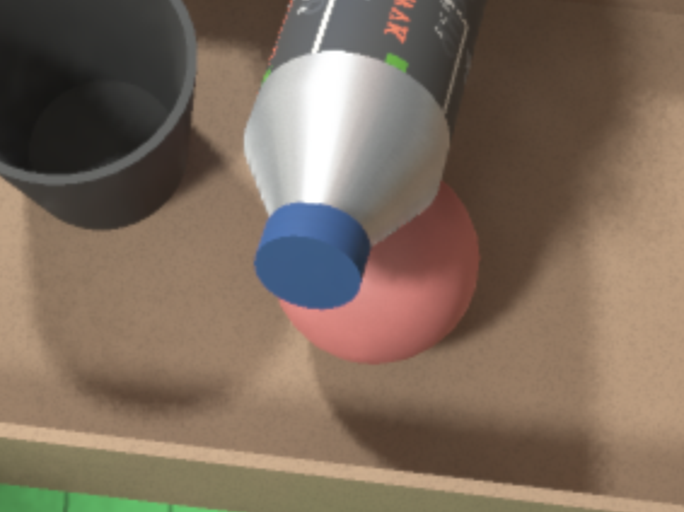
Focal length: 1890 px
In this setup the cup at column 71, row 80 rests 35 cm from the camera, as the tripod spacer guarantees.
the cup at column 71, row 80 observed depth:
35 cm
